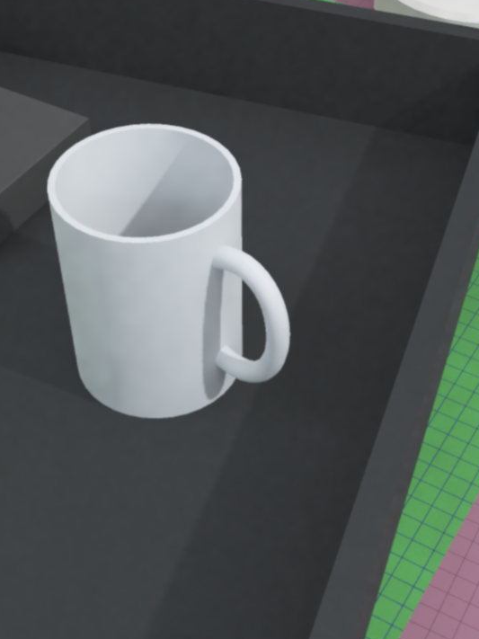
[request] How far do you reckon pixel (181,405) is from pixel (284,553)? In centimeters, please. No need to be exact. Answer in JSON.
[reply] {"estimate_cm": 9}
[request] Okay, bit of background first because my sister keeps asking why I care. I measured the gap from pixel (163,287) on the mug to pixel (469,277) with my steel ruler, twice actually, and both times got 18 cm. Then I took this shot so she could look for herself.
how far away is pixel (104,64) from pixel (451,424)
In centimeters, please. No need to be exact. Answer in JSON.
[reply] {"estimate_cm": 34}
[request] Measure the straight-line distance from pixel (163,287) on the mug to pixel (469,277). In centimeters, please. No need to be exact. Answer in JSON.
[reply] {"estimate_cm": 18}
